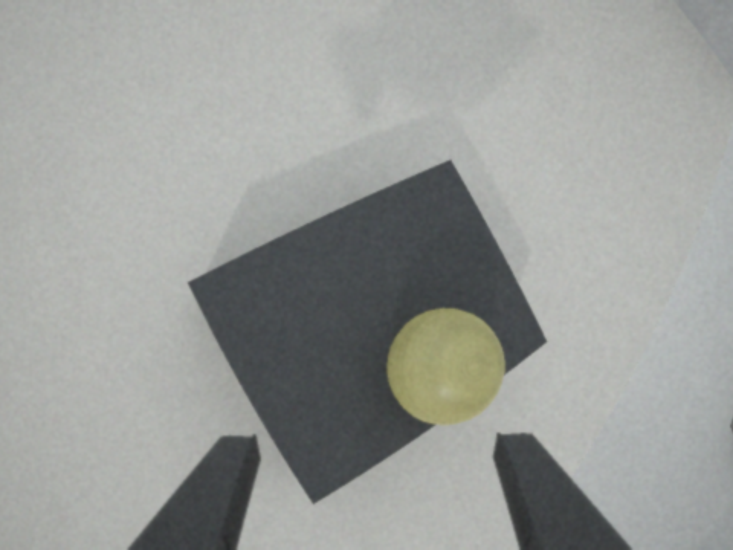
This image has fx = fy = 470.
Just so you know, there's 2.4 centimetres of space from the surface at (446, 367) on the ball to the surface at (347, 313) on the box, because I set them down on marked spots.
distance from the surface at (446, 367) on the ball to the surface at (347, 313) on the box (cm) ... 2.4
